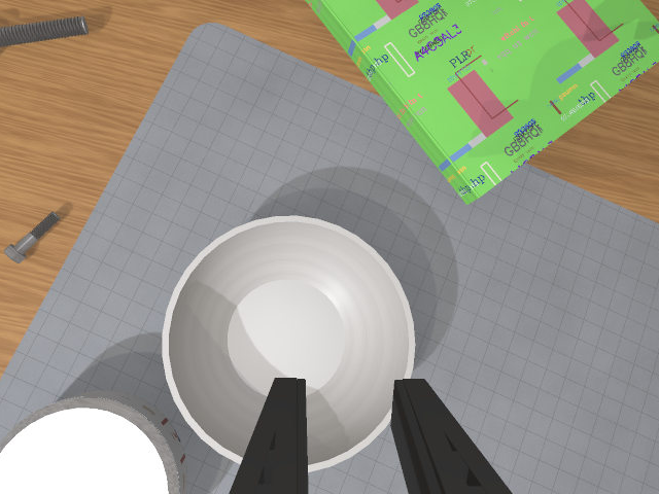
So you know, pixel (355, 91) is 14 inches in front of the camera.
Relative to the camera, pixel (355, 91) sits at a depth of 14 inches.
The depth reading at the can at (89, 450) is 9.9 inches.
